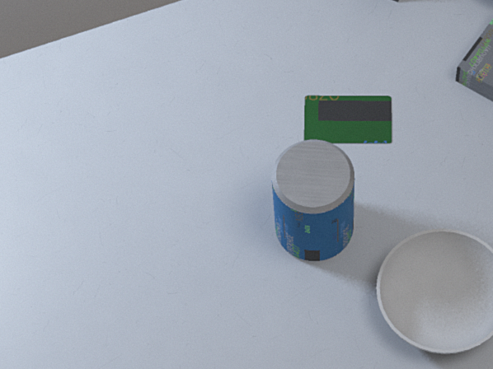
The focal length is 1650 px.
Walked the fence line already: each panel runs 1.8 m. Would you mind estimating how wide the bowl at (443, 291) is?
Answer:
Around 0.12 m.
